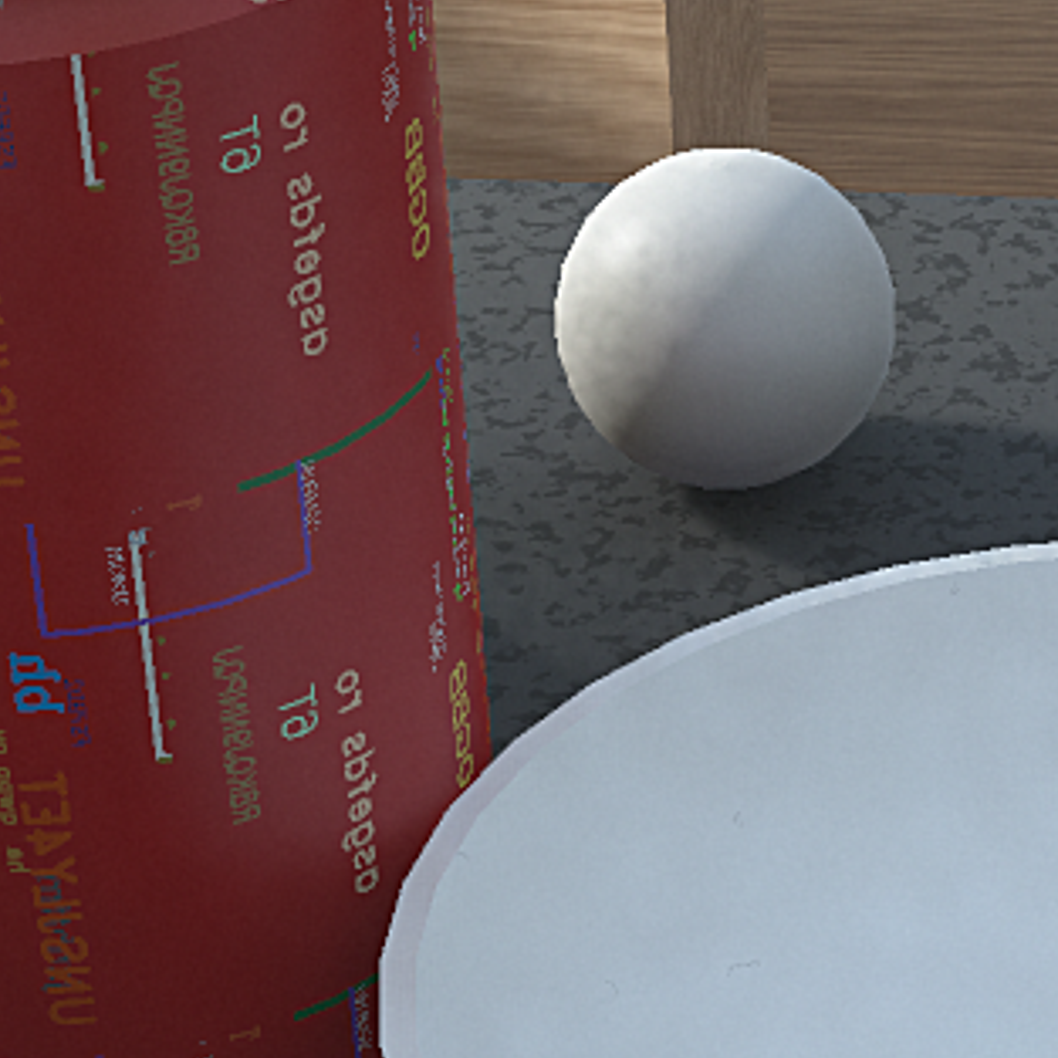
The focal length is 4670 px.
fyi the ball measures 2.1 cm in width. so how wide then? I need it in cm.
2.1 cm
